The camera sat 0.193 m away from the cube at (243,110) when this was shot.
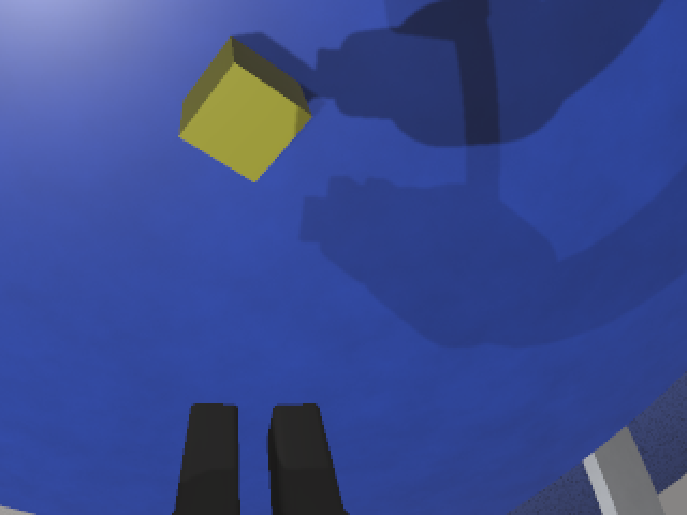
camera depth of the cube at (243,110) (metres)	0.193
